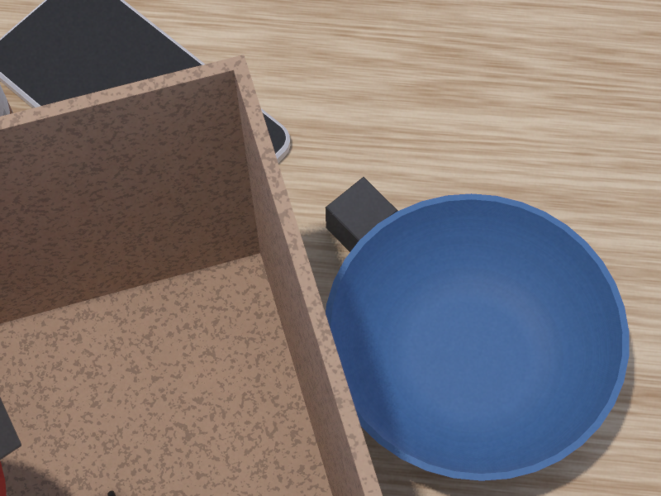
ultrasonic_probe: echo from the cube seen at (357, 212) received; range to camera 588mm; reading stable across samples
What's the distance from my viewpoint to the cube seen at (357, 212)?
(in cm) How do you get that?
Distance = 58.8 cm, as given
No estimate is needed, so the answer is 58.8 cm.
